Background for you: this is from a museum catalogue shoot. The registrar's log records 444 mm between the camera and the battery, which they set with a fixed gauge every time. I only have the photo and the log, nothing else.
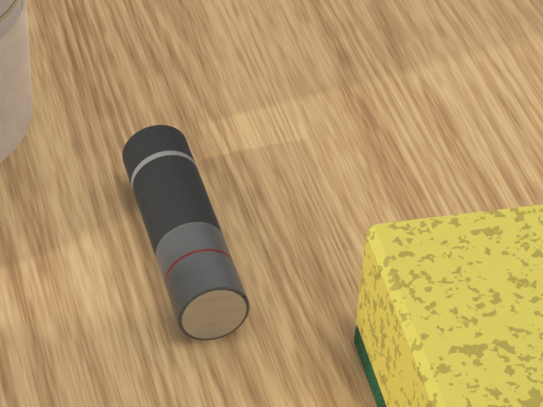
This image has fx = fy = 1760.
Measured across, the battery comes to 18 mm.
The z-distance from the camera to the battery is 444 mm.
